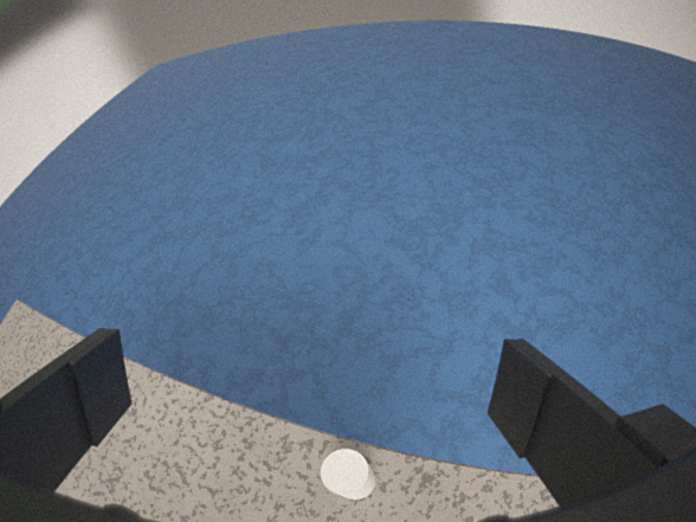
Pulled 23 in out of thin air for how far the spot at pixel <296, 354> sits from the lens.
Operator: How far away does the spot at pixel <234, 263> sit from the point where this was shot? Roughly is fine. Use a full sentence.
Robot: The depth of the spot at pixel <234, 263> is 59 in.
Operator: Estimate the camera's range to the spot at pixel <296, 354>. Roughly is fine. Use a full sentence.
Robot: Seen from the camera, the spot at pixel <296, 354> lies at a depth of 46 in.
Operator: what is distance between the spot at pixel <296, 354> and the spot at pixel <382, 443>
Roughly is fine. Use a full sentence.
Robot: Measured in 3D, the distance from the spot at pixel <296, 354> to the spot at pixel <382, 443> is 16 in.
